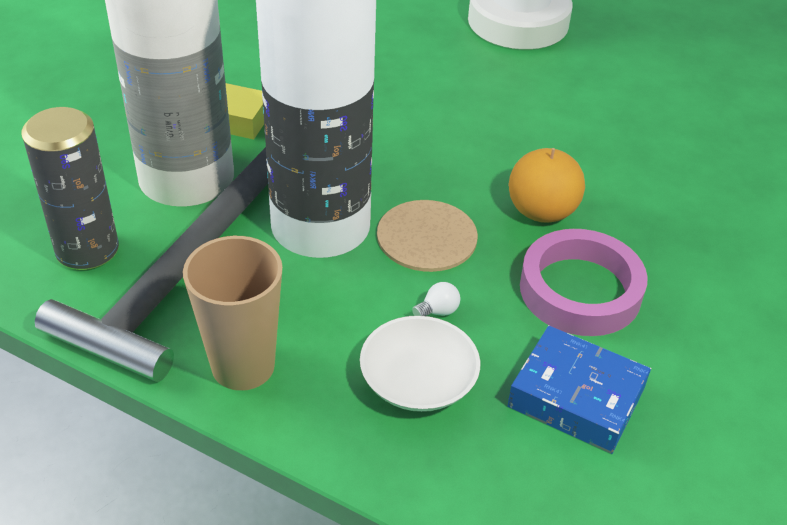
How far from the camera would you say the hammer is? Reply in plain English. 0.799 m or so.
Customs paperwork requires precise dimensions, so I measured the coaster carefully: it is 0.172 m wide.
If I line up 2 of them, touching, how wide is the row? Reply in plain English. Going by the figure you gave, it's 0.344 m.
